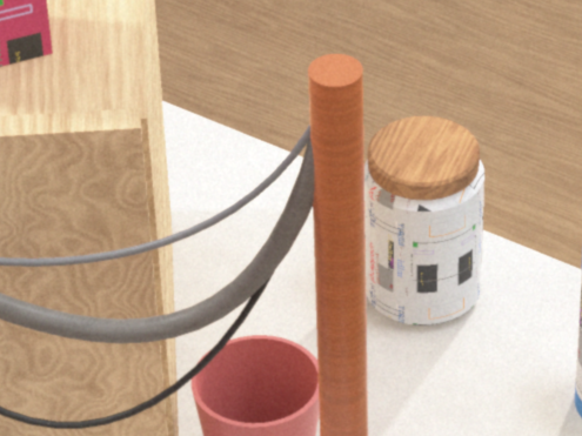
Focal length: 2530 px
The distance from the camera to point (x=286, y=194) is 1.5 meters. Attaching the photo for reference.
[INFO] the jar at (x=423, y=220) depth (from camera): 1.4 meters.
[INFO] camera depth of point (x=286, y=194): 1.5 meters.
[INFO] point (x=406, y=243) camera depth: 1.4 meters.
